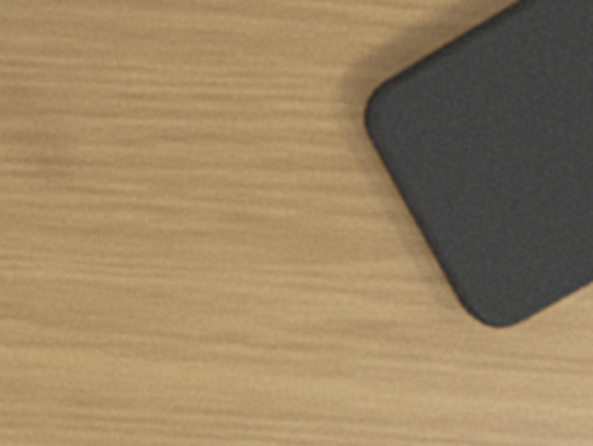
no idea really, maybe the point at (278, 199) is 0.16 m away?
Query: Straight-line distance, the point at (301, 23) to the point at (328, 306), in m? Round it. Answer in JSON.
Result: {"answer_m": 0.07}
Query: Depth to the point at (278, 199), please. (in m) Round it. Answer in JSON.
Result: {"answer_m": 0.22}
